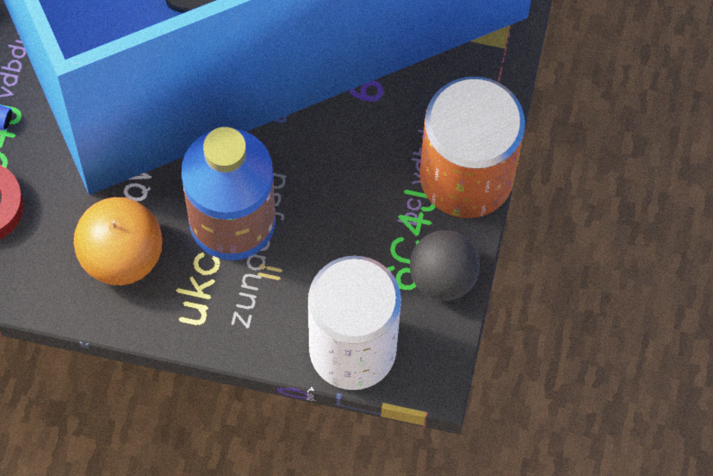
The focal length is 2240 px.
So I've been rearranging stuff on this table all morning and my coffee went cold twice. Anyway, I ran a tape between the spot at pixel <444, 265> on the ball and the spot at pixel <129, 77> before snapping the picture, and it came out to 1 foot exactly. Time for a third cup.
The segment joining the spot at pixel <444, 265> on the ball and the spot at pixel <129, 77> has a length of 1 foot.
